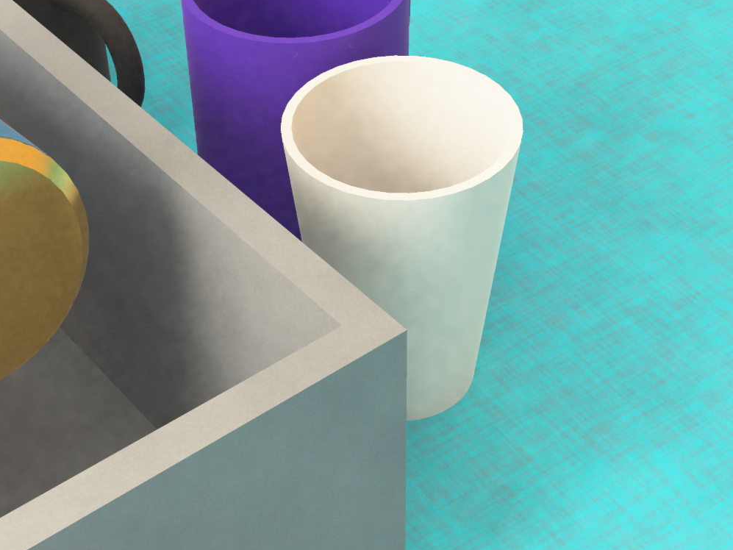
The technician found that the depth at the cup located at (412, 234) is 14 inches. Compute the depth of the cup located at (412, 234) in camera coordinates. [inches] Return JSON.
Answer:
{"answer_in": 14}
